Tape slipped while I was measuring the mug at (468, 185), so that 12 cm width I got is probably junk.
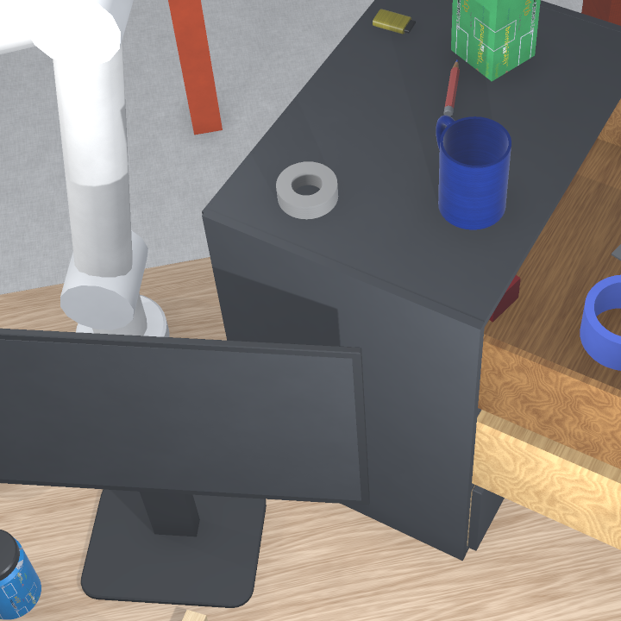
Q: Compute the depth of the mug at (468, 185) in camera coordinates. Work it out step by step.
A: Physical size ≈ 6.8 cm
Edges: (439, 171), (508, 175)
Size in the image = √((508 - 439)² + (175 - 171)²) = 69 px
Focal length ≈ 1250 px
Depth = focal length · physical size / size in the image = 1250 · 6.8 / 69 = 123.2 cm
